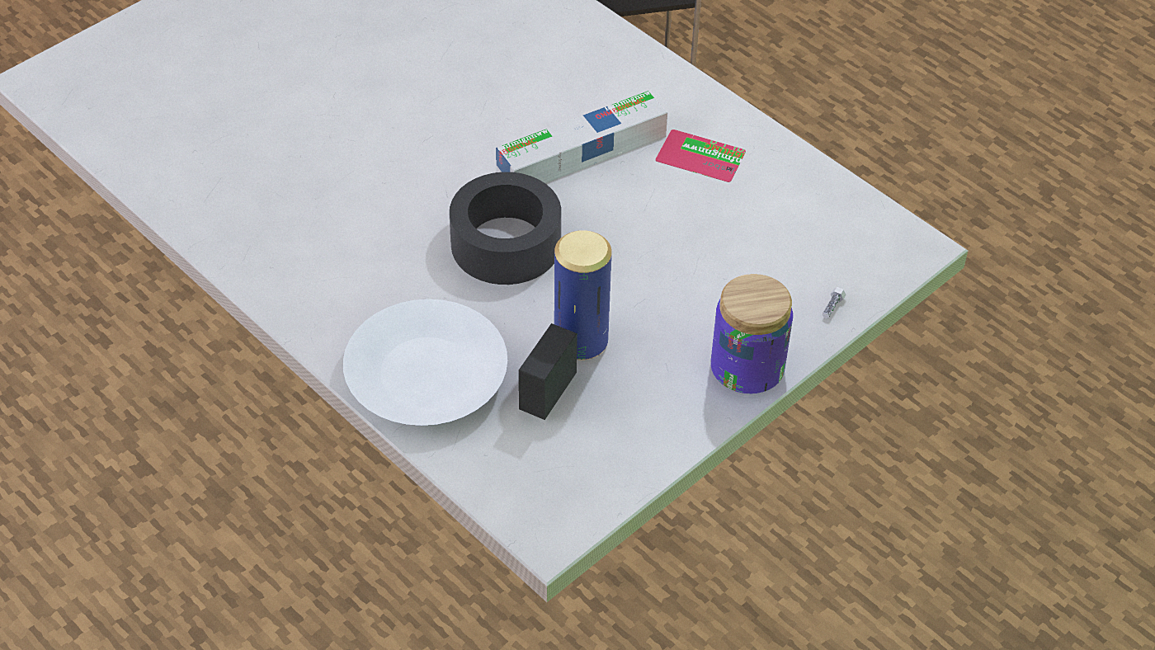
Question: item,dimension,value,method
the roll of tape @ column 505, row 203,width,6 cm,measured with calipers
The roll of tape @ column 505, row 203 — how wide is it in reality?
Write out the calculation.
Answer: Actual span ≈ 6.0 cm, as given
So the width is 6.0 cm.
